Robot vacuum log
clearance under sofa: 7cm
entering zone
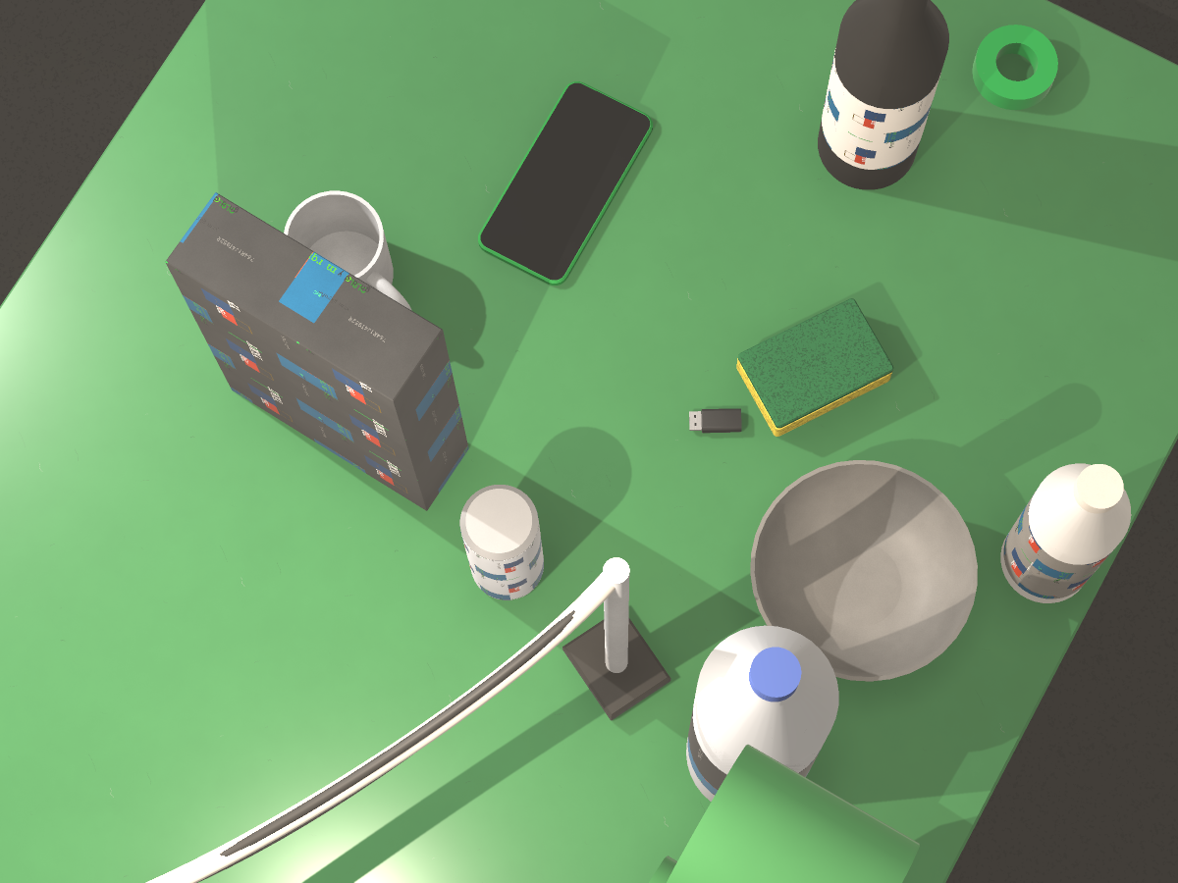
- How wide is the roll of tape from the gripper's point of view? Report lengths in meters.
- 0.06 meters
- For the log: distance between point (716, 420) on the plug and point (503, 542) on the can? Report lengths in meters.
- 0.23 meters
